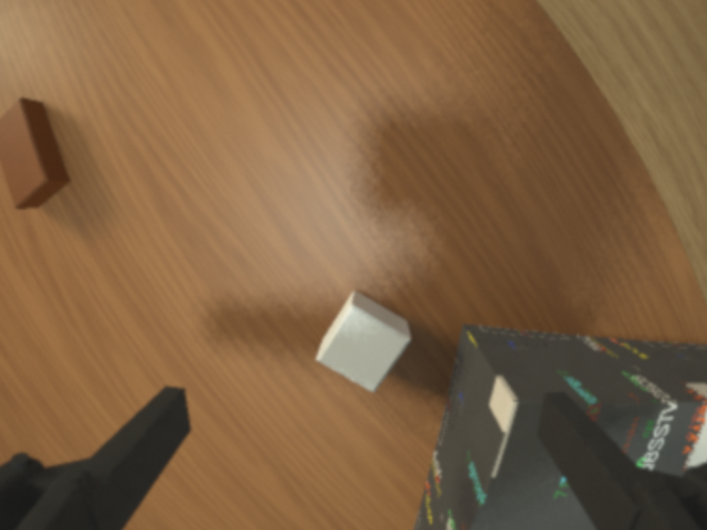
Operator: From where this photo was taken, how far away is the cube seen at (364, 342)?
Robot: I'd say 0.181 meters.
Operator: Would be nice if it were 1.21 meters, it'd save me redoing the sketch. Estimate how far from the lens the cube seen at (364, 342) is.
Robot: Maybe 0.181 meters.
